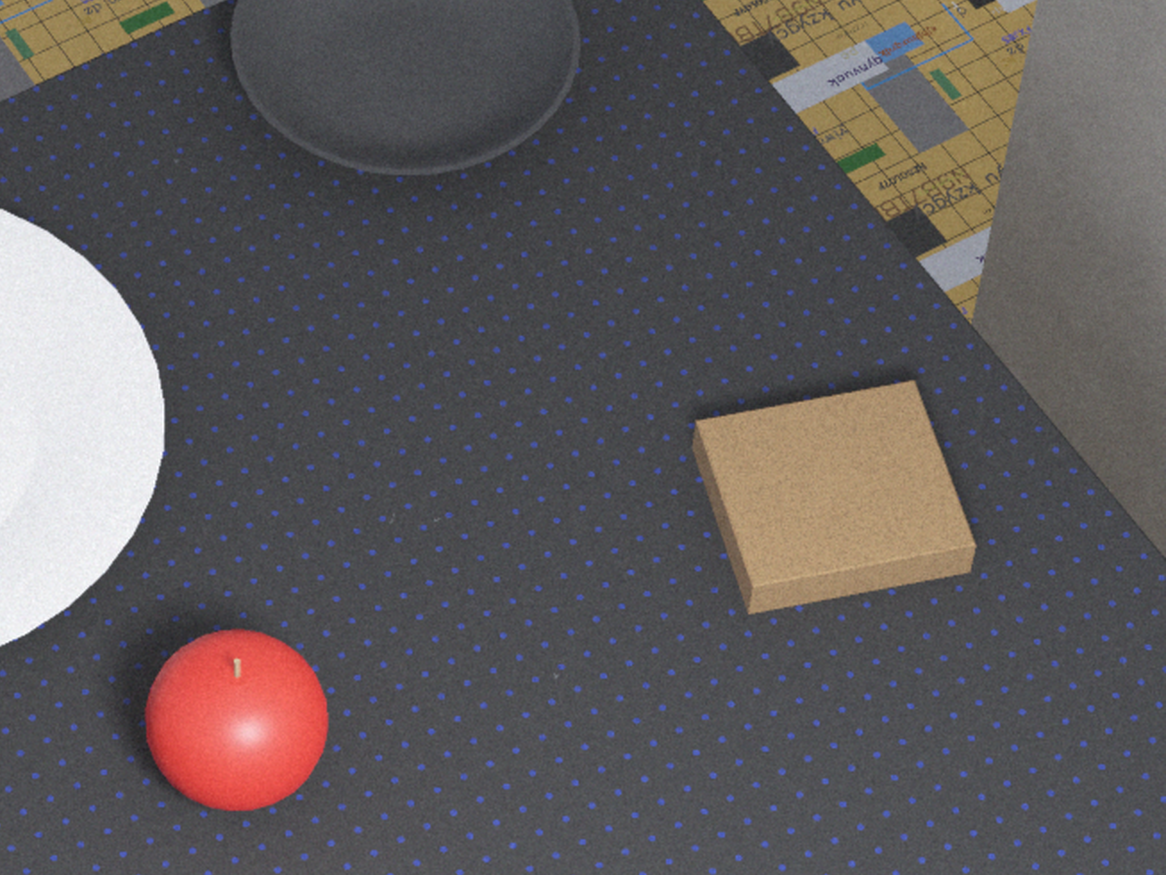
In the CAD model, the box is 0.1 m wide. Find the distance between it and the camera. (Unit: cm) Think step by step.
Physical span: about 10.0 cm (your figure)
Edges: (717, 518), (948, 474)
Span in pixels = sqrt((948 - 717)^2 + (518 - 474)^2) = 235 px
Focal length: about 5240 px
Distance = focal length * physical span / span in pixels = 5240 * 10.0 / 235 = 223.0 cm
